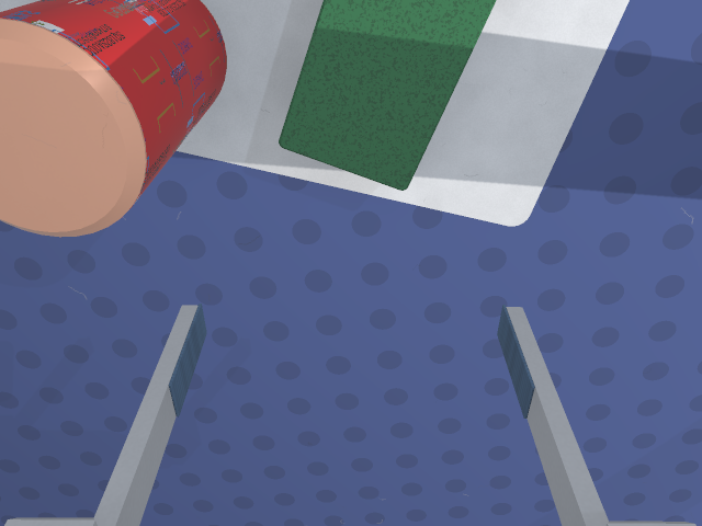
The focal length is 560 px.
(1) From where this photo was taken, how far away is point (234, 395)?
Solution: 0.386 meters
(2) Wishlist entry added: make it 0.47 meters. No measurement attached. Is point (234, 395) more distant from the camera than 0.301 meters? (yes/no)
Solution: Yes
